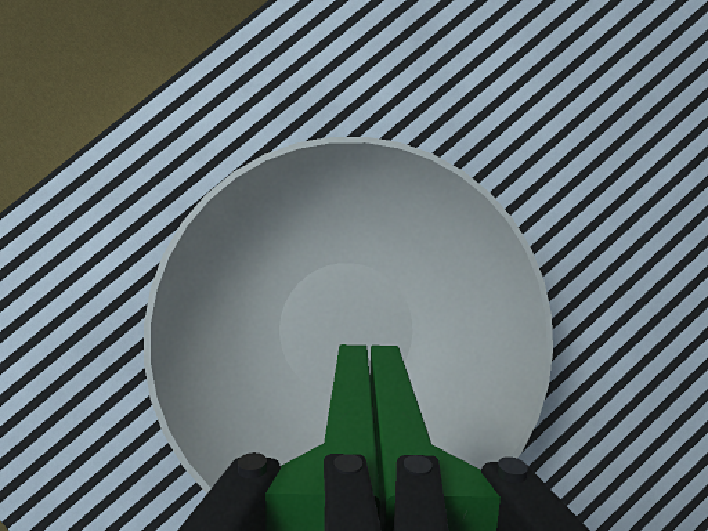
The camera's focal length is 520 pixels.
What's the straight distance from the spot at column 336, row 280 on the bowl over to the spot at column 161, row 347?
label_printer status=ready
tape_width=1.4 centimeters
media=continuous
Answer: 10.7 centimeters.
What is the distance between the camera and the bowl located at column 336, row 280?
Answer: 30.8 centimeters.
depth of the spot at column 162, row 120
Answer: 31.1 centimeters.
